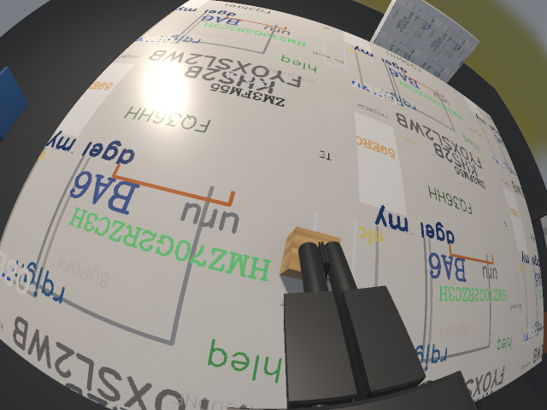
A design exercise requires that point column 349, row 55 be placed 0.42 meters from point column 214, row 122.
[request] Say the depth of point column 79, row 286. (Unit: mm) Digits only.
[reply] 144
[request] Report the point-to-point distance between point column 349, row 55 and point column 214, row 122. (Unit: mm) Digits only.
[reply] 310
